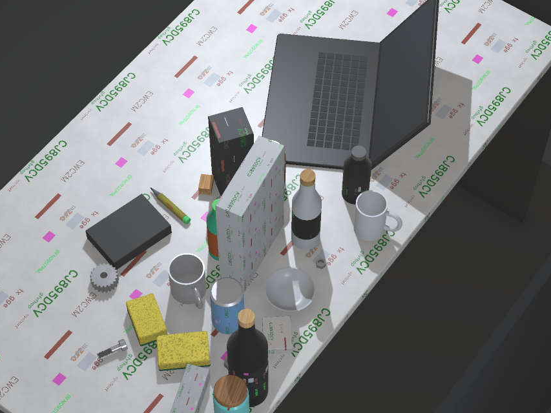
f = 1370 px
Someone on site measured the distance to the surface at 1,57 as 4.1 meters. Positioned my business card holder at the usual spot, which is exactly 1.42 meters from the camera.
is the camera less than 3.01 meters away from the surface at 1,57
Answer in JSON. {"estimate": false}
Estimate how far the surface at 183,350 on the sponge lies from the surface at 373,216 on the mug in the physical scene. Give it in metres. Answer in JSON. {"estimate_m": 0.47}
